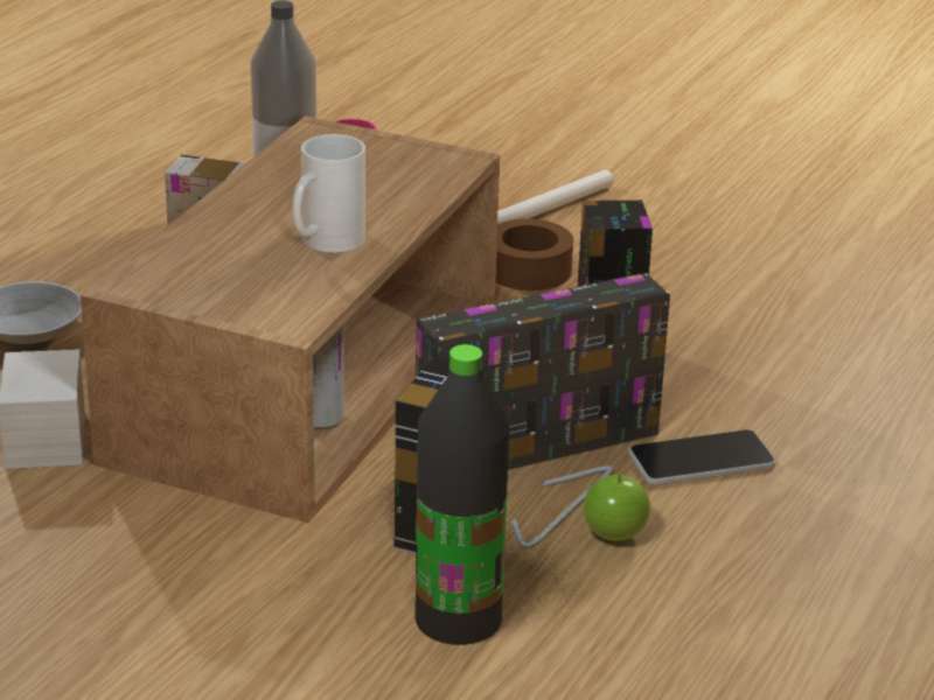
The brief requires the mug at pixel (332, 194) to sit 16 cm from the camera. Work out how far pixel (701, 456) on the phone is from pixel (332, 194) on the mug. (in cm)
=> 51 cm.
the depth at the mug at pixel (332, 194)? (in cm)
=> 224 cm.
